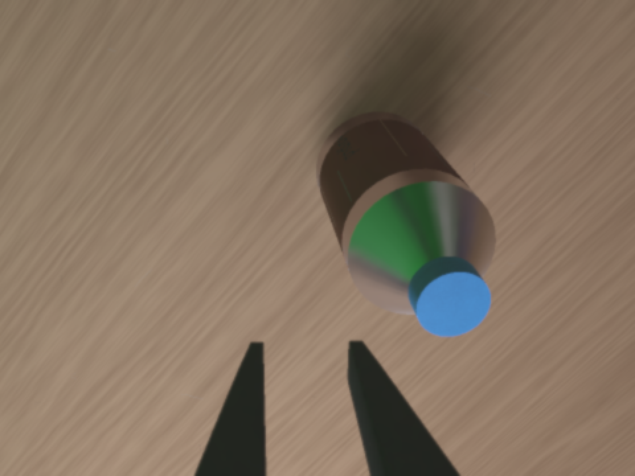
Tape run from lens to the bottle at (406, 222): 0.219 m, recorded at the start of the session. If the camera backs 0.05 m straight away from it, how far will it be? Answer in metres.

0.269 m

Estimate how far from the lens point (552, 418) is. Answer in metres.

0.387 m

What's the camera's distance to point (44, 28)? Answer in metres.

0.259 m

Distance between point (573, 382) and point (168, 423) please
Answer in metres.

0.215 m

